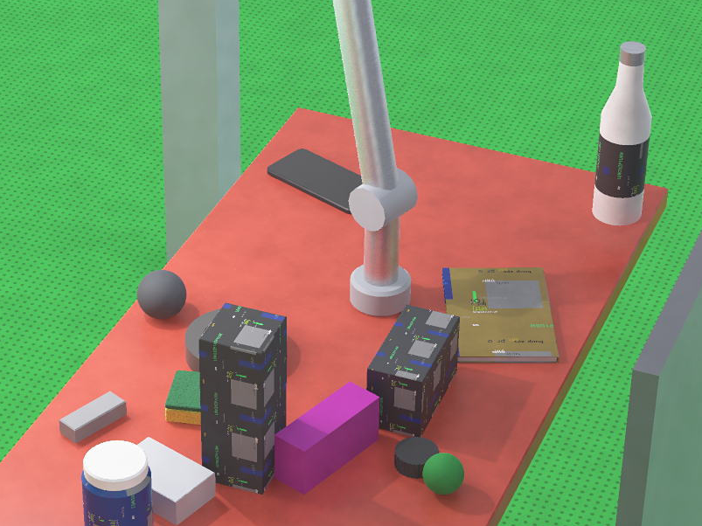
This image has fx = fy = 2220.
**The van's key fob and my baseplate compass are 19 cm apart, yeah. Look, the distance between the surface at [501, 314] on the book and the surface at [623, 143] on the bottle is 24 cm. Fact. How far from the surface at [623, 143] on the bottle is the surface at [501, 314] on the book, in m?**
0.24 meters.

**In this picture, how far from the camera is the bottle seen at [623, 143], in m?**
2.32 meters.

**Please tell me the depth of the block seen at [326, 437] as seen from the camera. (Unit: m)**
2 meters.

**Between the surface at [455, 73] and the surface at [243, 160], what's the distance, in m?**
0.5 meters.

